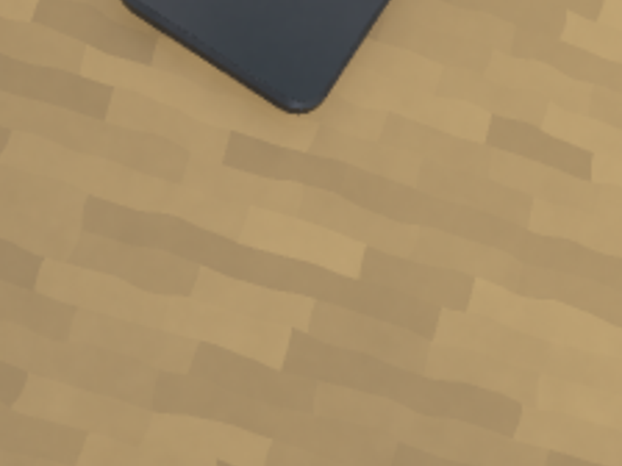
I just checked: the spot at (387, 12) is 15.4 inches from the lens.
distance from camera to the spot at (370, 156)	14.9 inches
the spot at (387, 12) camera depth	15.4 inches
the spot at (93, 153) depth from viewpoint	14.3 inches
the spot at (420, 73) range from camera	15.3 inches
